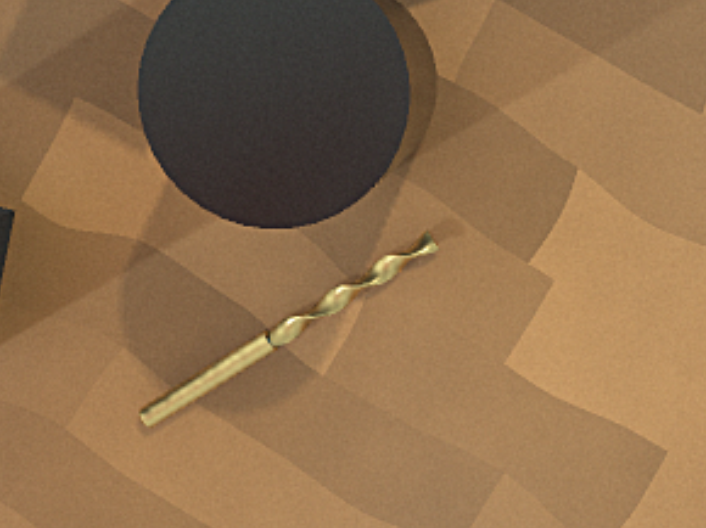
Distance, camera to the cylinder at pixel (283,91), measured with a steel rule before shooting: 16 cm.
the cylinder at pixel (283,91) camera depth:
16 cm
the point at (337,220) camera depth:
21.1 cm
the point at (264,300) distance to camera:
21.6 cm
